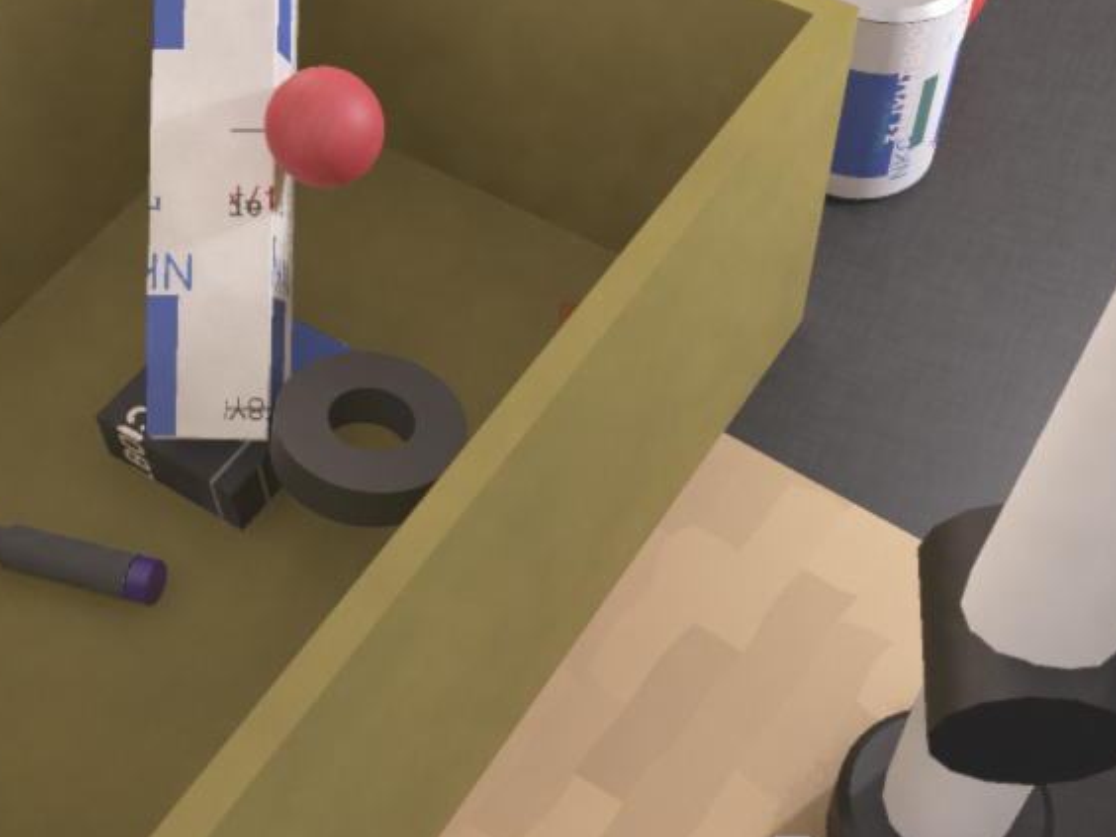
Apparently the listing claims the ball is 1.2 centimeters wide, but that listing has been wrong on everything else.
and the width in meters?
0.041m.
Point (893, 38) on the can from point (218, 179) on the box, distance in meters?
0.277m.
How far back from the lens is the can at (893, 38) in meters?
0.665m.
